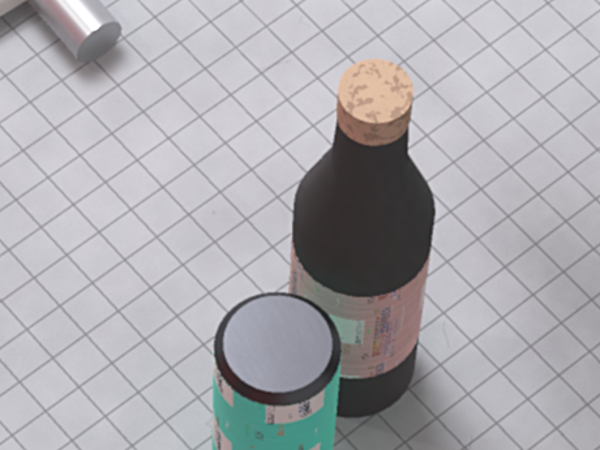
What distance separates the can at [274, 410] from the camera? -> around 1.28 m
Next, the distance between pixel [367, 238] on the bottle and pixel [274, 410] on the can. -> around 0.08 m
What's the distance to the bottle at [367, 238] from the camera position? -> around 1.29 m
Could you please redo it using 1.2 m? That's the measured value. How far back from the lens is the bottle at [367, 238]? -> 1.2 m
